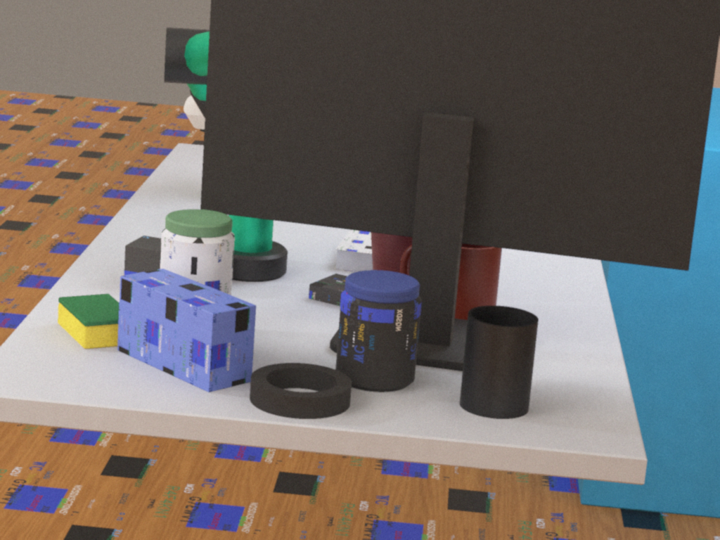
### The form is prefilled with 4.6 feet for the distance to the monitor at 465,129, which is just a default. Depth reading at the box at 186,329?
6.1 feet

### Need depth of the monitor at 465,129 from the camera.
6.4 feet

